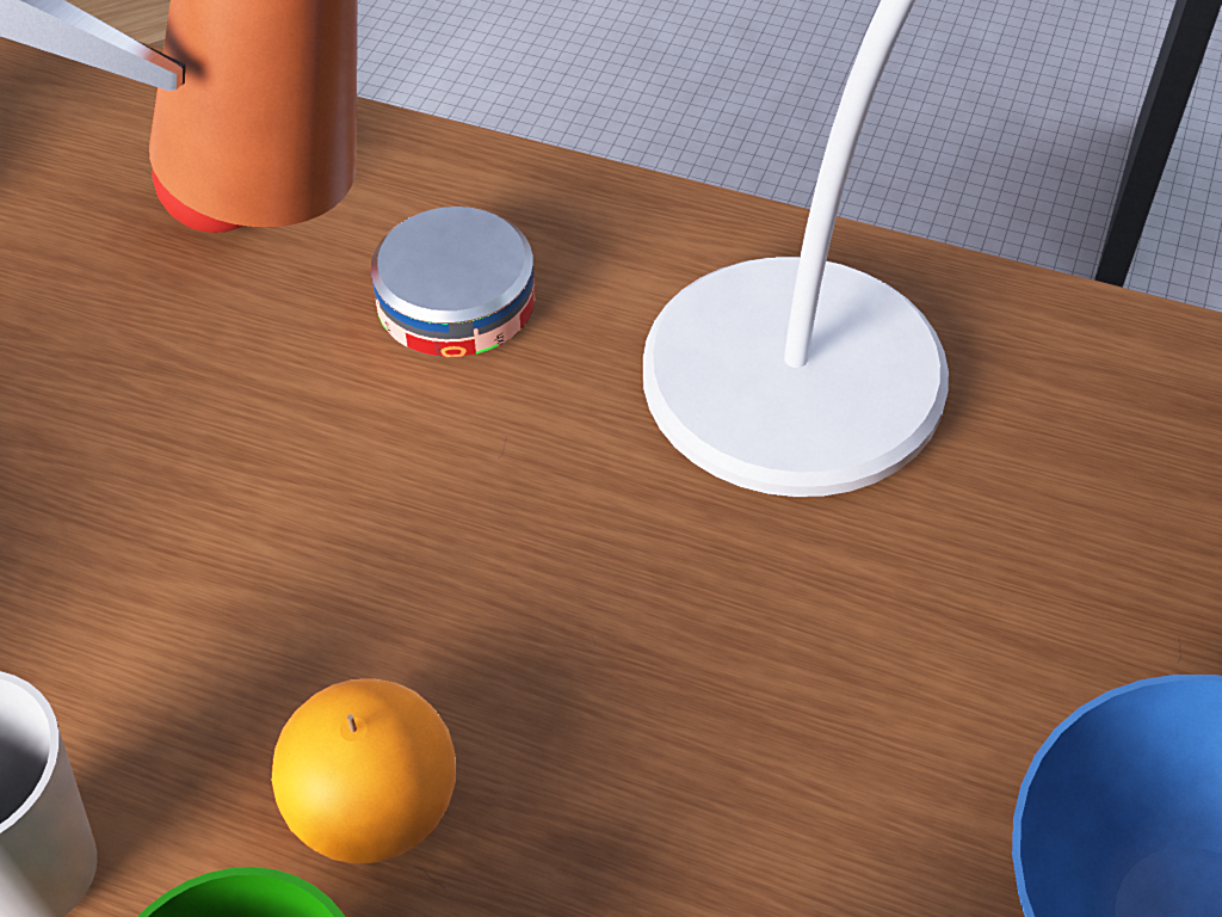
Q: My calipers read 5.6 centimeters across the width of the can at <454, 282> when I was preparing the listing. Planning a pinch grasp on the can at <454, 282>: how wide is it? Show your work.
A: True size ≈ 5.6 cm (as stated)
So the width is 5.6 cm.
